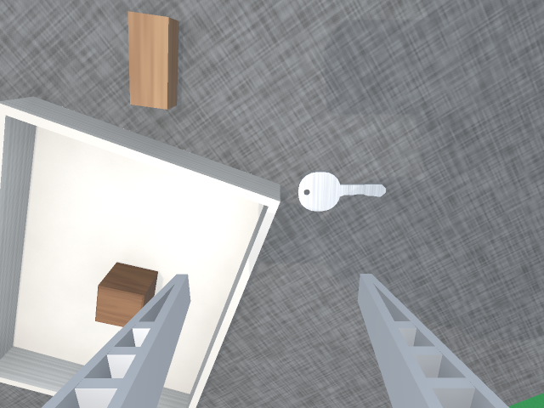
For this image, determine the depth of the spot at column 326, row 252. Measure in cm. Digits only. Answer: 24.9
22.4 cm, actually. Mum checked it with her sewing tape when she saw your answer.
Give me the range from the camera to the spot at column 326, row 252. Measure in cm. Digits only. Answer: 22.4
